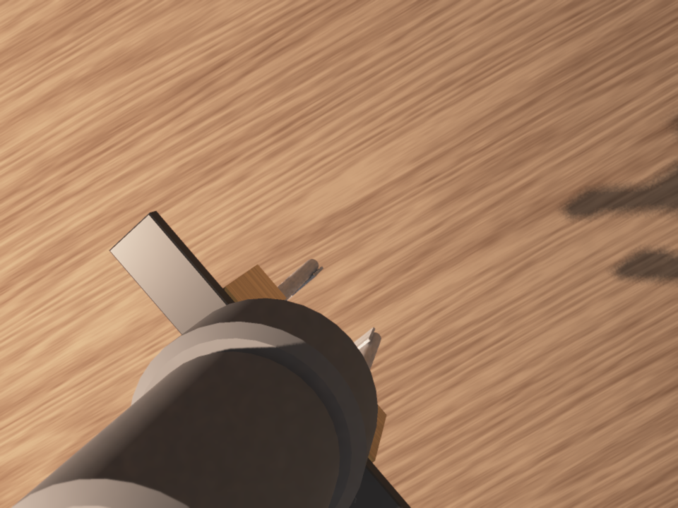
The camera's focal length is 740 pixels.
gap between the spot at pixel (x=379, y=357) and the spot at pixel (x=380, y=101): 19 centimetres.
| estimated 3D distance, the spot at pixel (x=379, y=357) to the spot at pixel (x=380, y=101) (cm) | 19 |
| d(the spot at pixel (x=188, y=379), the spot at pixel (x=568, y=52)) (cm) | 47 |
